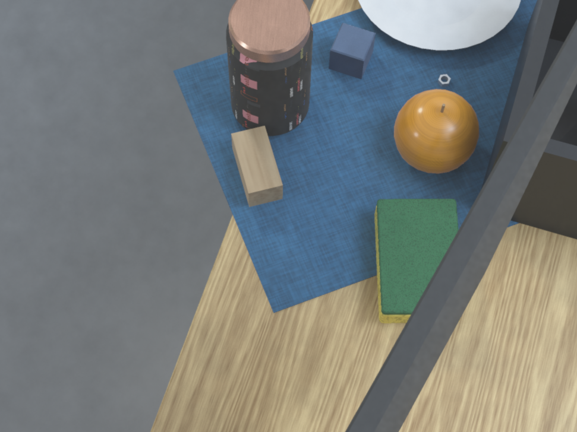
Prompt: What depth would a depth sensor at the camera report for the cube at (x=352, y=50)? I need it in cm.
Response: 92.1cm.

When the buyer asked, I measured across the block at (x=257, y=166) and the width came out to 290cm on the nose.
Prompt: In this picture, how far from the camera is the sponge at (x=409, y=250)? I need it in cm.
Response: 85.1cm.

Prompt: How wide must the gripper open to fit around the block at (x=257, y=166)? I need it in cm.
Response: About 3.2cm, going by the photo. Is 290cm a typo?

